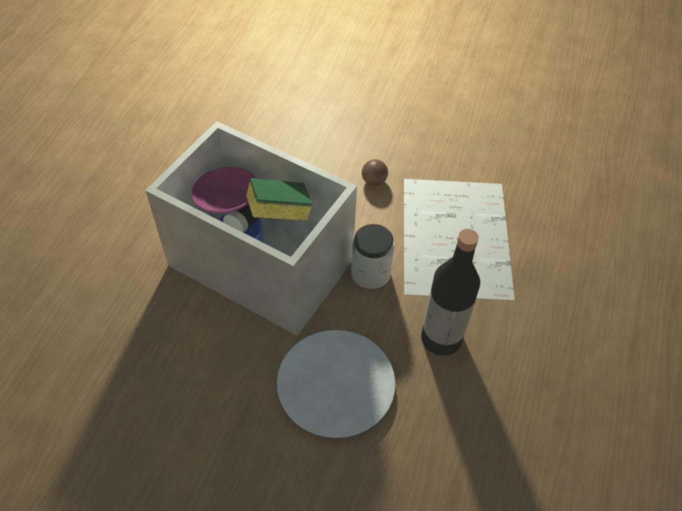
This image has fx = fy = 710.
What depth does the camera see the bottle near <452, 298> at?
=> 1130 millimetres
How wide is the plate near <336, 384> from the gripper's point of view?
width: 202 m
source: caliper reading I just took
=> Roughly 202 millimetres. The 202 m figure must have the wrong number or unit.
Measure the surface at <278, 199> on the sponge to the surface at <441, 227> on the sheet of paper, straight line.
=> 401 millimetres
